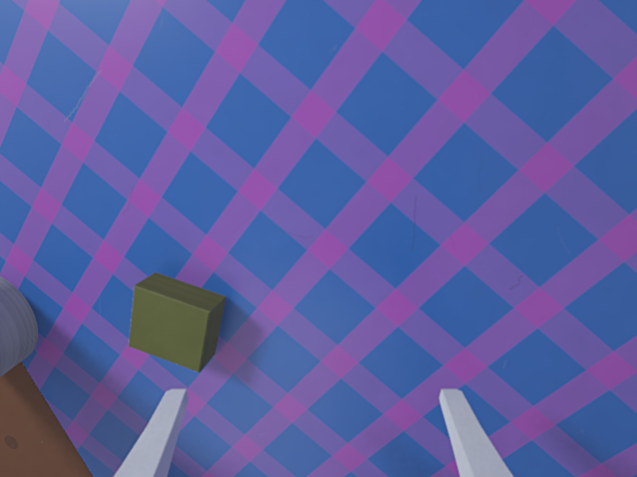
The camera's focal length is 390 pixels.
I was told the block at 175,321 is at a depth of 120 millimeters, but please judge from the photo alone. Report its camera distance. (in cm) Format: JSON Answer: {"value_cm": 14.2}
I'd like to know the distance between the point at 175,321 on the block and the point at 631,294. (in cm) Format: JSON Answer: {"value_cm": 15}
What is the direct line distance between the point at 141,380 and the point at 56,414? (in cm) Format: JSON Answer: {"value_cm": 5.9}
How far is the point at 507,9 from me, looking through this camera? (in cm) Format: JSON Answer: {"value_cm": 10.5}
